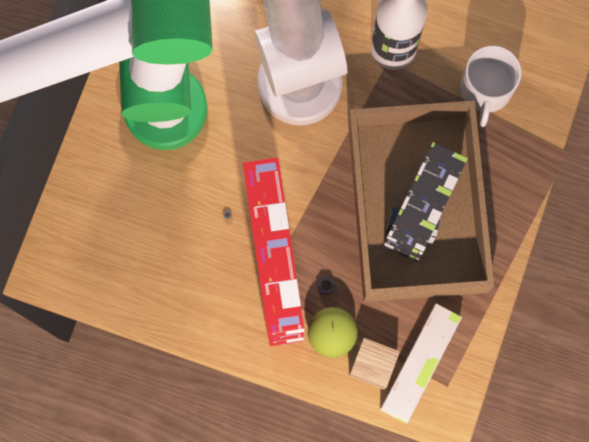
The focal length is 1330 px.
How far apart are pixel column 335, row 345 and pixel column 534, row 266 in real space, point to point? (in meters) ~0.89 m
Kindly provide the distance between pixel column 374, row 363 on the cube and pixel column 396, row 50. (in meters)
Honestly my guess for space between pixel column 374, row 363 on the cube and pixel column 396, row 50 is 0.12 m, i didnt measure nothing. ~0.5 m
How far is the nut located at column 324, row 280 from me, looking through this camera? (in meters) ~2.12 m
